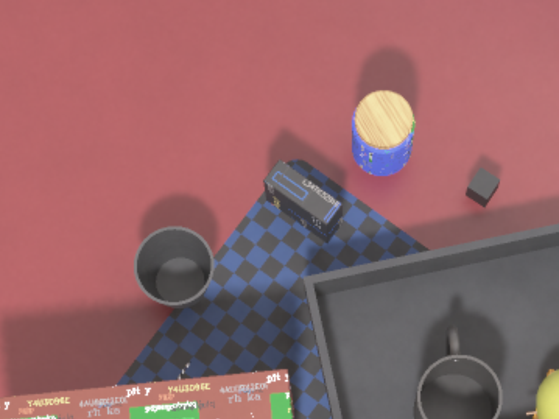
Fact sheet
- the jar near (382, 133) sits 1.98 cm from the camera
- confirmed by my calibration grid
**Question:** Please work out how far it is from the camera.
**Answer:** Roughly 1.98 meters. The 1.98 cm figure must have the wrong number or unit.

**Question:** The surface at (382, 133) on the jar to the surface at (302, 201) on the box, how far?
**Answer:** About 0.1 meters apart.

